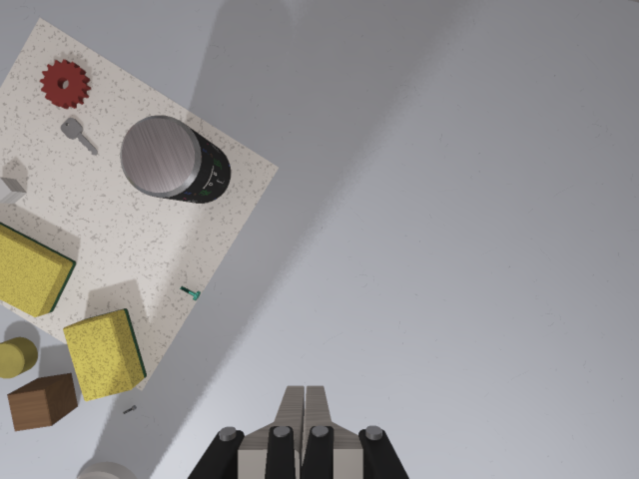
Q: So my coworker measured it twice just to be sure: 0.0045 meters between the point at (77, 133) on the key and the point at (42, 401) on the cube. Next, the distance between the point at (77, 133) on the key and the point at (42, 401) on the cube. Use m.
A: I think there's been a mix-up: it looks like 0.312 meters, not 0.0045 meters.
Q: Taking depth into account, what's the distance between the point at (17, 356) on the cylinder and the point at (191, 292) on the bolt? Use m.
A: Around 0.217 meters.
